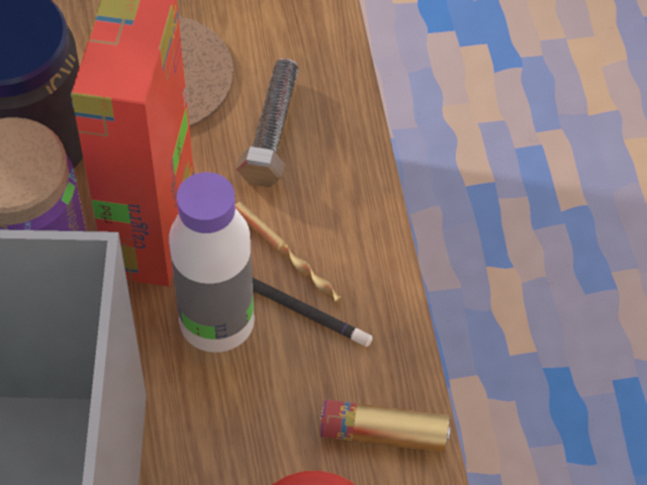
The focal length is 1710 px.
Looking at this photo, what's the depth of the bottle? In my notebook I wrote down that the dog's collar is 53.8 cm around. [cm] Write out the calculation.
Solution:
True size ~ 4.2 cm
Edge pixels: (172, 265), (249, 259)
Size in the image = sqrt((249 - 172)**2 + (265 - 259)**2) = 77 px
Depth = focal length * true size / size in the image = 1710 * 4.2 / 77 = 93.3 cm
